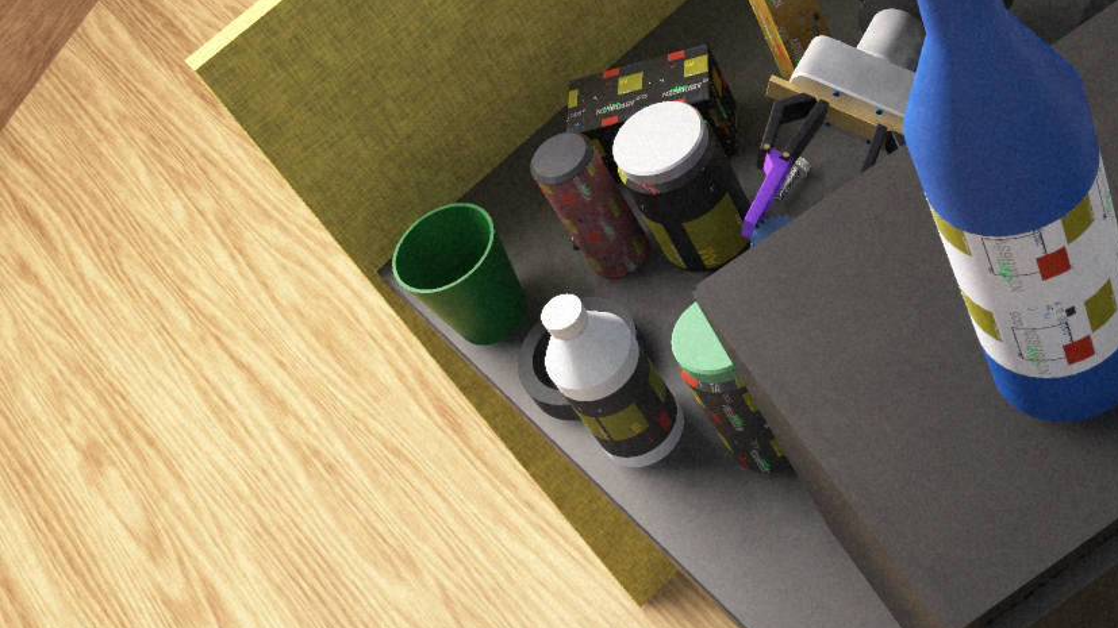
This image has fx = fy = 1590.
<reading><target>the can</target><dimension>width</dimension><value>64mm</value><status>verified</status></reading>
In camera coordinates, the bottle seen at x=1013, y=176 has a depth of 802mm.
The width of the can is 64mm.
